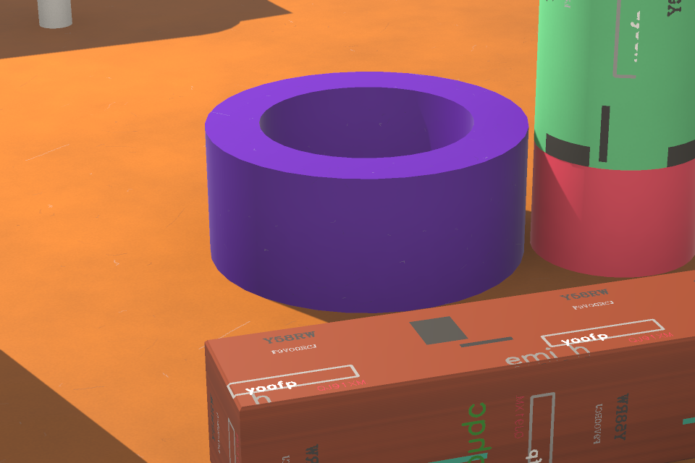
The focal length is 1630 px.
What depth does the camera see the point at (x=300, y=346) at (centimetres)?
43.6
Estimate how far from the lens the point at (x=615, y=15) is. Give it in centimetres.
53.1
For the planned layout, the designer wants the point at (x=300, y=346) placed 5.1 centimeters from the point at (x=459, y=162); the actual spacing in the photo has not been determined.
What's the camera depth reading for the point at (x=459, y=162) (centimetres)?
53.7
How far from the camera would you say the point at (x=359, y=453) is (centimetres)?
42.1
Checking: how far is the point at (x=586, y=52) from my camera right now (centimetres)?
54
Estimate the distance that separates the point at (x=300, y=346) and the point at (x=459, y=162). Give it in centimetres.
12.4
